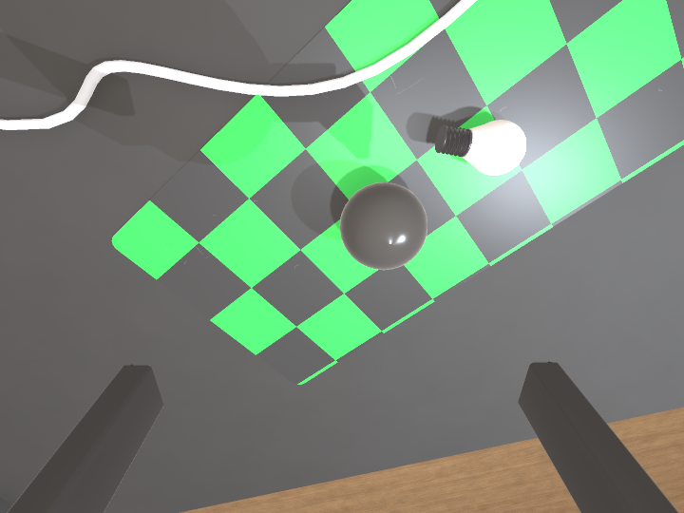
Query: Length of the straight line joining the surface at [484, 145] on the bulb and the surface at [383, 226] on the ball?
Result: 78 mm.
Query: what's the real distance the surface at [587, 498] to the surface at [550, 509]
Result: 2449 mm.
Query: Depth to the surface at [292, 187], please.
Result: 236 mm.
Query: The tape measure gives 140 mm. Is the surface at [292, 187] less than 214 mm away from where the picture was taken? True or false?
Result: True.
